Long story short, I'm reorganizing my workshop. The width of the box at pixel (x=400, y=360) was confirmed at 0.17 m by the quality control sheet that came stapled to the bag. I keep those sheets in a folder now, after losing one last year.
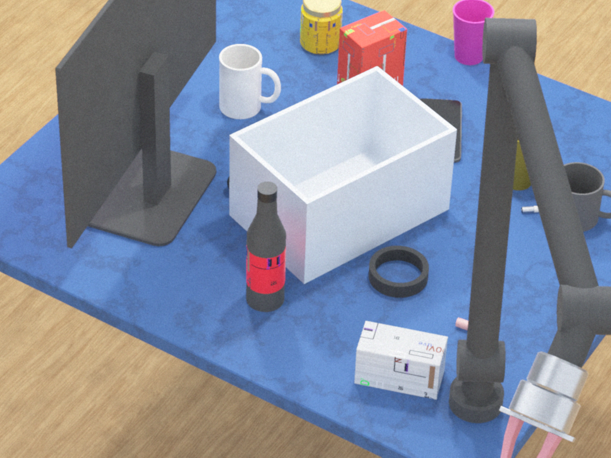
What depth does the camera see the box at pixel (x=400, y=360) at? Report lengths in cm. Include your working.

True size ≈ 17.0 cm (from the question)
Opposite edges: (357, 351), (444, 368)
Size in pixels = √((444 - 357)² + (368 - 351)²) = 89 px
Focal length ≈ 2100 px
Distance from the camera = focal length × true size / size in pixels = 2100 × 17.0 / 89 = 401.1 cm
